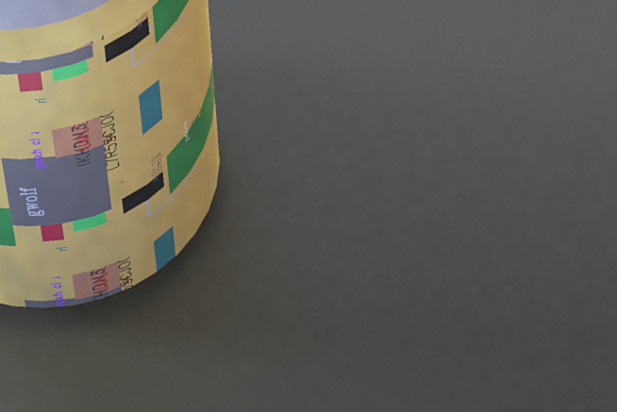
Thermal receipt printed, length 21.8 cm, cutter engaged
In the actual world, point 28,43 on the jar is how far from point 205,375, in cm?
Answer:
11.5
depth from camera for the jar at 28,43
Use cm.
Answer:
76.1
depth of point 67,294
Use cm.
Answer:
84.1
